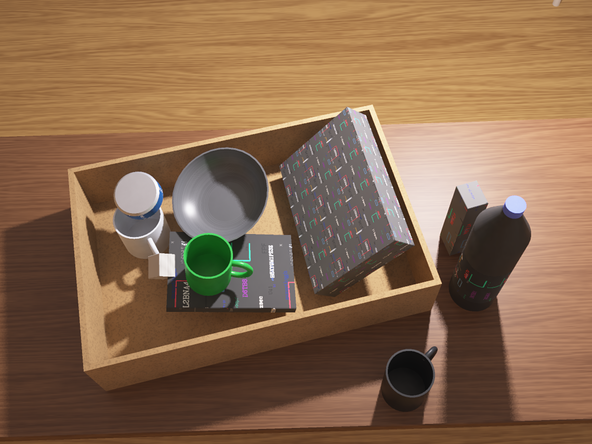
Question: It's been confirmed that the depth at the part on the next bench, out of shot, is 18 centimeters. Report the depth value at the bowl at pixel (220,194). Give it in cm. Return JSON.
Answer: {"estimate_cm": 122.4}

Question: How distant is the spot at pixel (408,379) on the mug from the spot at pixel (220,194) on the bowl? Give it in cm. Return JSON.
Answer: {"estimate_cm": 48.6}

